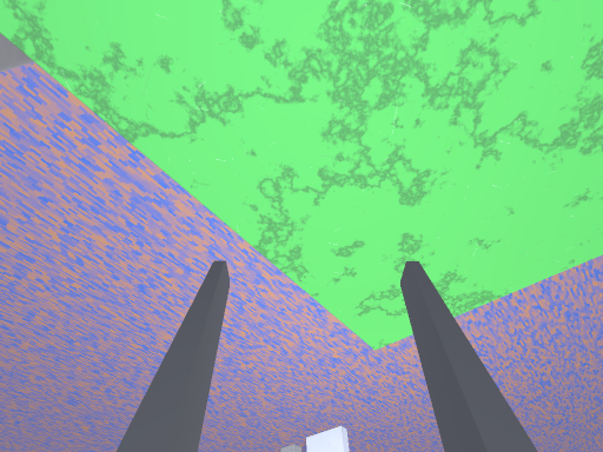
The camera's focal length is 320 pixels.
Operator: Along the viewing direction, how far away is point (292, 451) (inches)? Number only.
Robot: 89.6
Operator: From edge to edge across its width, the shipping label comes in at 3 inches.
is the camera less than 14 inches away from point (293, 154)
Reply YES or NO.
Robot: YES
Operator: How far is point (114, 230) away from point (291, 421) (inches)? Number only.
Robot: 66.4
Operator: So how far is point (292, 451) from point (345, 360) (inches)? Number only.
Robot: 43.9
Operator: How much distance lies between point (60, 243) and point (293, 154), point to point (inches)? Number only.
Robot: 49.2
